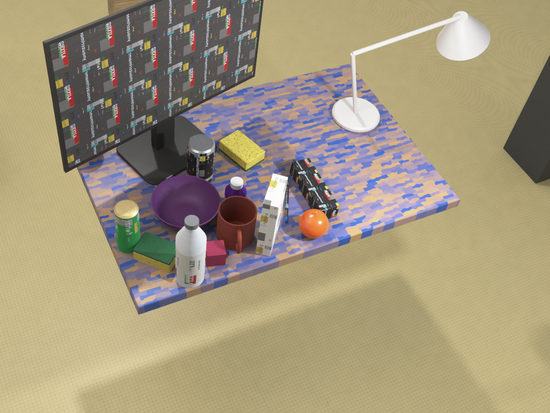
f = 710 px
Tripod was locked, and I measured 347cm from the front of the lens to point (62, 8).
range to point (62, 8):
347cm.
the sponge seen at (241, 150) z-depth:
183cm.
